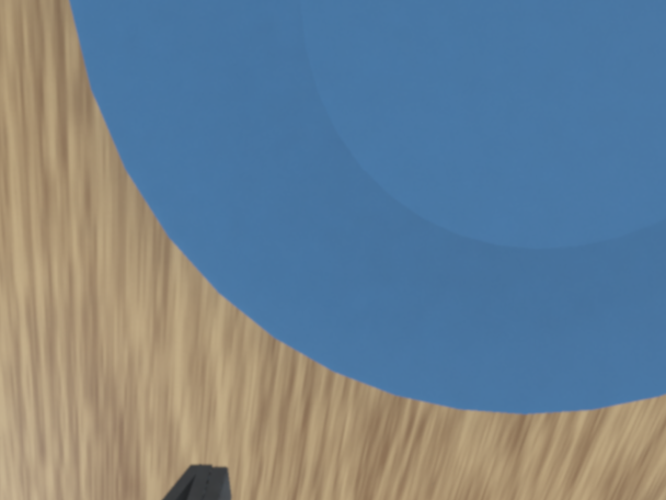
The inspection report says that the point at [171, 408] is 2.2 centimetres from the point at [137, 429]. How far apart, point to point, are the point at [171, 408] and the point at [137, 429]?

2.2 centimetres

